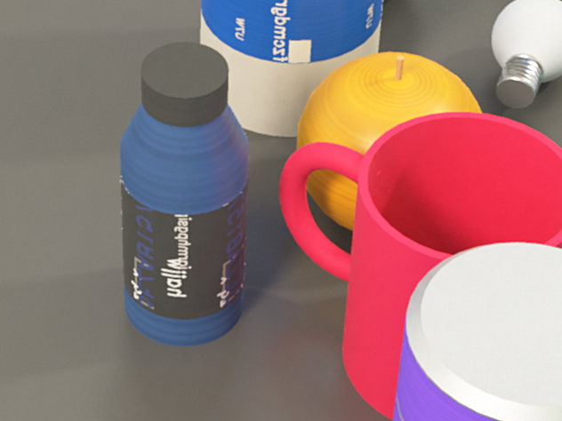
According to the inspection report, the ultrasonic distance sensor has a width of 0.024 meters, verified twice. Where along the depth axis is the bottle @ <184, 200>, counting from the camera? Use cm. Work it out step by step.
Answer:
Real size ~ 4.5 cm
Edge pixels: (121, 194), (247, 194)
Apparent size = 247 - 121 = 126 px
Focal length ~ 1830 px
Distance from the camera = focal length * real size / apparent size = 1830 * 4.5 / 126 = 65.4 cm
